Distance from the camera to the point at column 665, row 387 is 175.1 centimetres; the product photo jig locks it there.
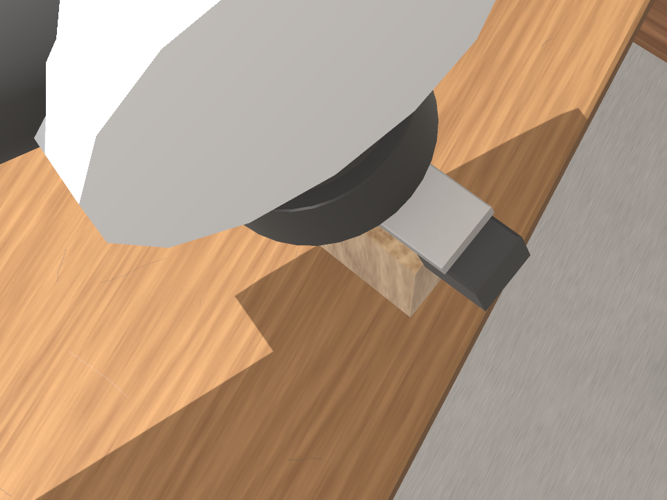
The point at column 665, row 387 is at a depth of 175.1 centimetres.
